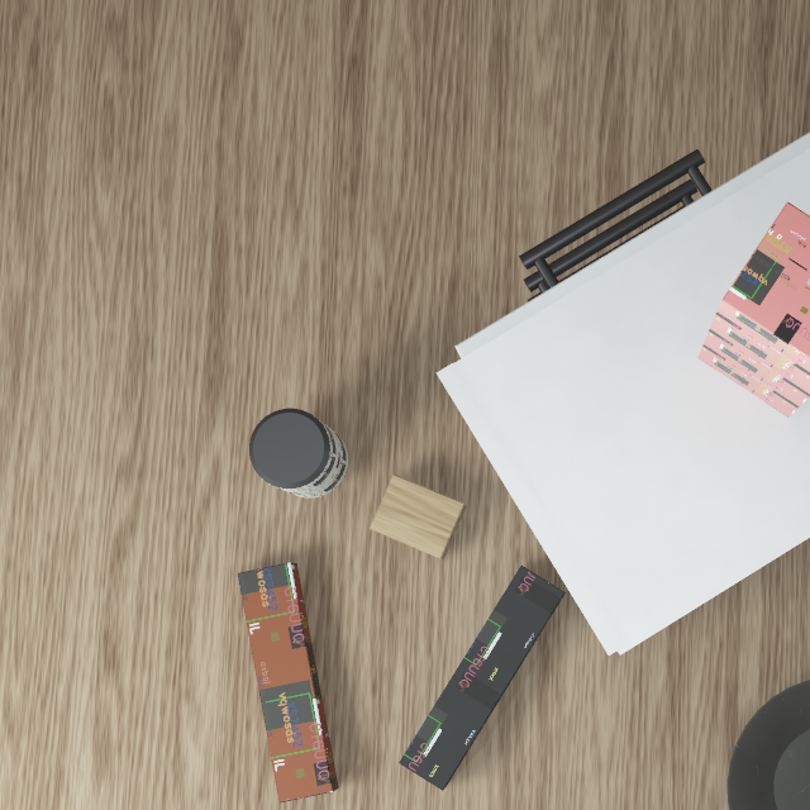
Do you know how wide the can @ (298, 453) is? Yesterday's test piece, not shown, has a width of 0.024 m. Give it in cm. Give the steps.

Depth ≈ 149.0 cm
Opposite edges: (276, 487), (320, 421)
Span in the image = √((320 − 276)² + (487 − 421)²) = 79 px
Focal length ≈ 1830 px
Physical span = depth × span in the image / focal length = 149.0 × 79 / 1830 = 6.4 cm
